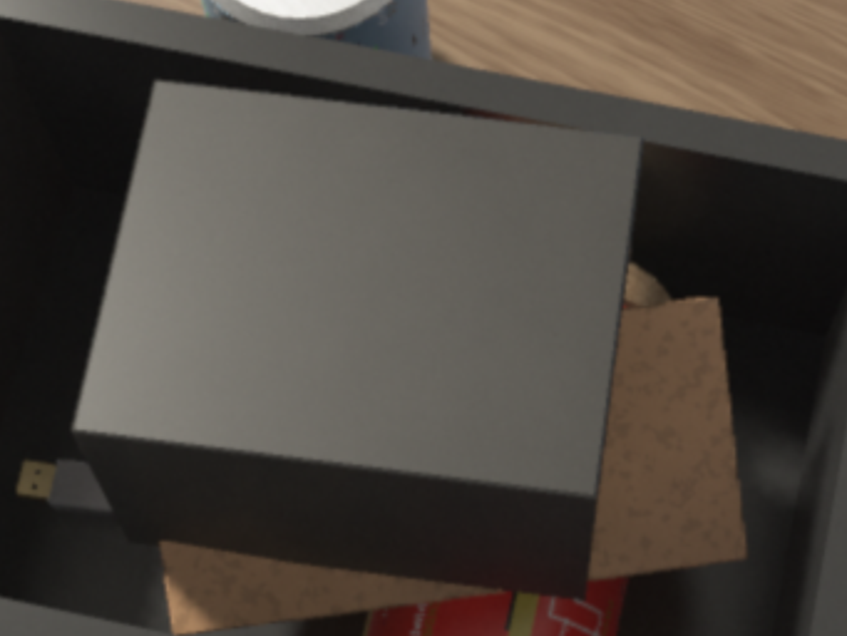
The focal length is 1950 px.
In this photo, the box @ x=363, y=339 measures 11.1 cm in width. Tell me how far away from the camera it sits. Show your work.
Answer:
Real span = 11.1 cm (your figure)
Edge pixels: (104, 303), (614, 369)
Span in the image = √((614 − 104)² + (369 − 303)²) = 514 px
Depth = focal length × real span / span in the image = 1950 × 11.1 / 514 = 42.1 cm
